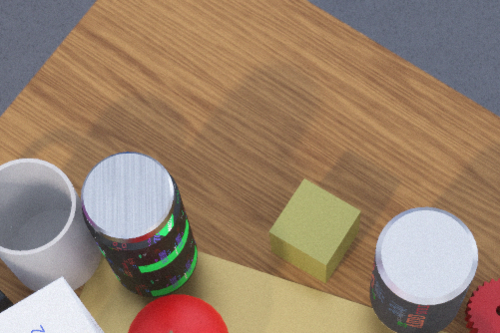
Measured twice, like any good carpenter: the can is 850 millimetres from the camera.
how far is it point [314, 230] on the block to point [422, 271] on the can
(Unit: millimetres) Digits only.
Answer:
110
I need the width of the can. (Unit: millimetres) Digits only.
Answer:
71
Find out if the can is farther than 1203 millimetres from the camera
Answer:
no
